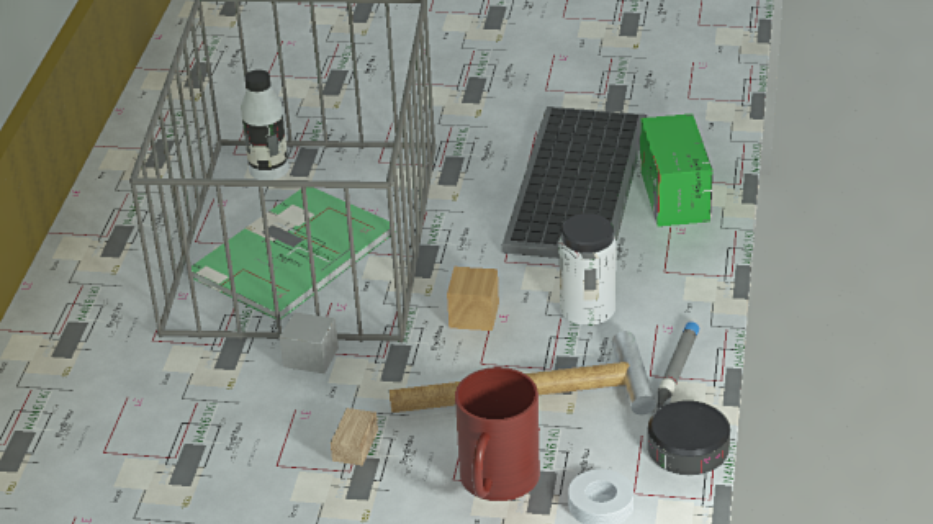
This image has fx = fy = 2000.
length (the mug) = 0.4 feet
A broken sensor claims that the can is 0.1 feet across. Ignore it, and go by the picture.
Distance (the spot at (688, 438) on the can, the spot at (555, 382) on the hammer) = 0.6 feet
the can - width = 0.3 feet
